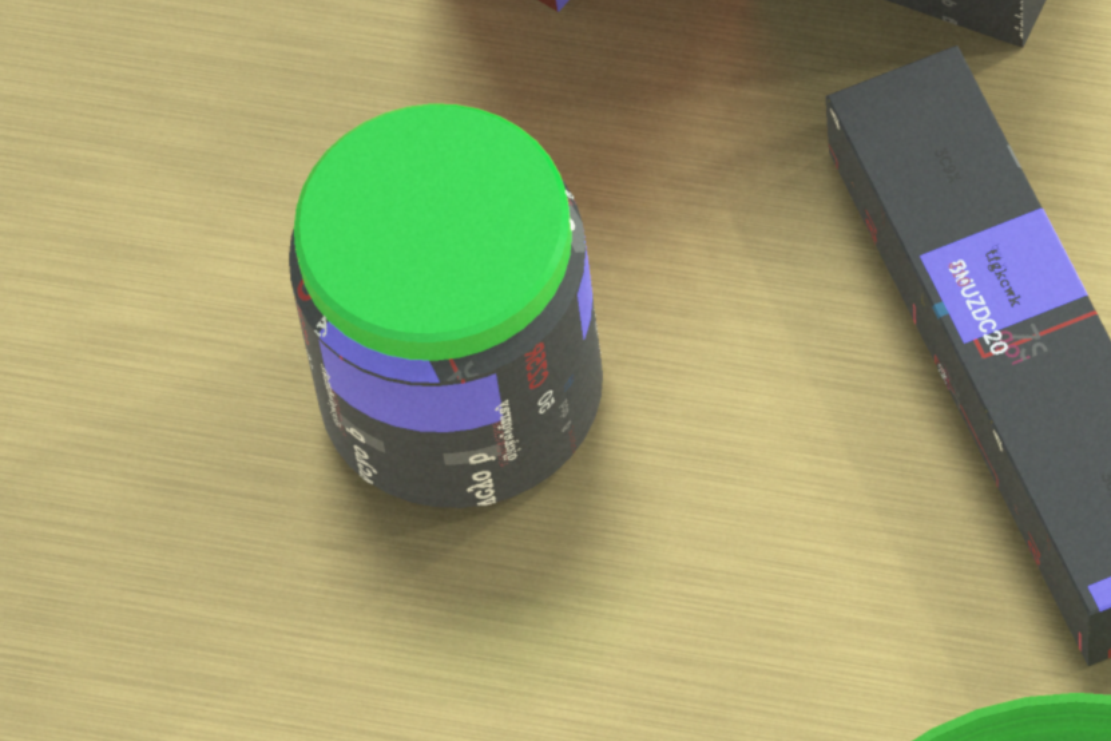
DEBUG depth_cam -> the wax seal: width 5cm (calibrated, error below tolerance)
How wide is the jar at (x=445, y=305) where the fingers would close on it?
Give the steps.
Distance ≈ 181.1 cm
Opposite edges: (300, 325), (589, 286)
Span in pixels = √((589 − 300)² + (325 − 286)²) = 292 px
Focal length ≈ 6060 px
Real span = distance × span in pixels ÷ focal length = 181.1 × 292 ÷ 6060 = 8.7 cm
